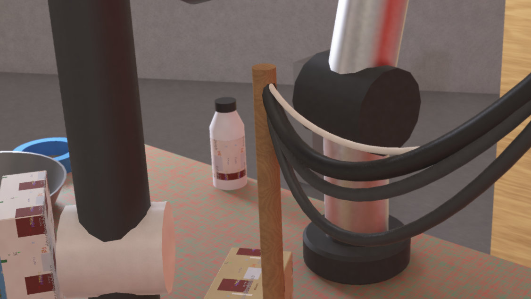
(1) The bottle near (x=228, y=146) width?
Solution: about 47 millimetres
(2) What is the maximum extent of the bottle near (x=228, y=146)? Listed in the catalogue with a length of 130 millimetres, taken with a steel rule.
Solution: 130 millimetres
